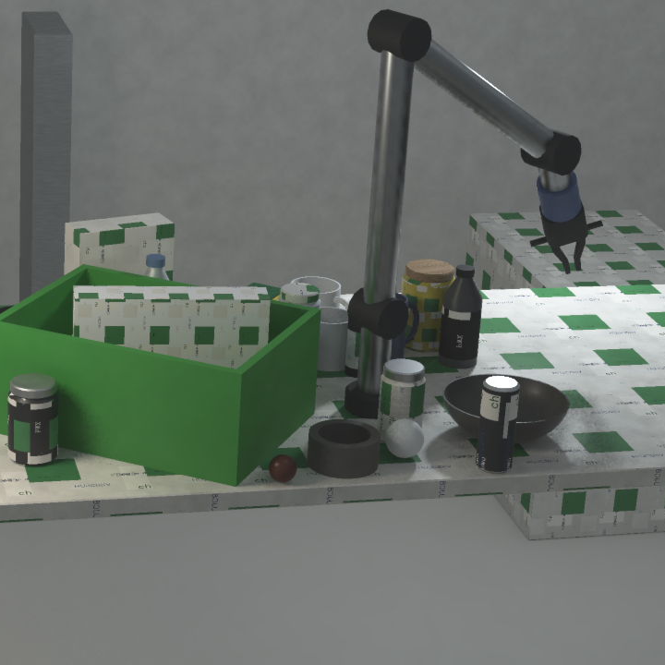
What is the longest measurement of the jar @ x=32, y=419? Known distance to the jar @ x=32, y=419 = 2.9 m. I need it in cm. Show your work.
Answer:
Depth ≈ 290.0 cm (given)
Edge pixels: (32, 373), (32, 465)
Apparent size = 465 - 373 = 92 px
Focal length ≈ 2050 px
Actual size = depth × apparent size / focal length = 290.0 × 92 / 2050 = 13.0 cm
